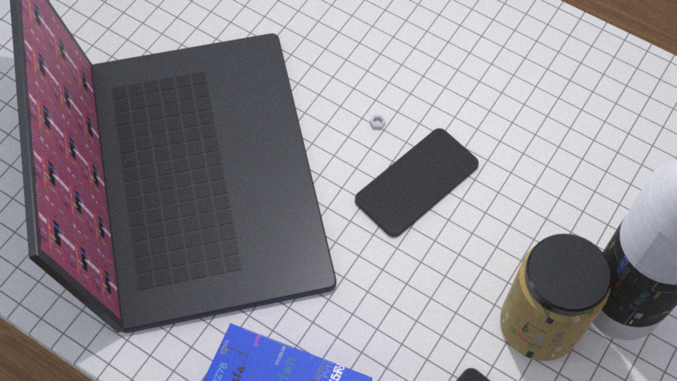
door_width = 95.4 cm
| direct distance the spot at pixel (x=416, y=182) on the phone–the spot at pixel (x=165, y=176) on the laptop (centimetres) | 28.5 |
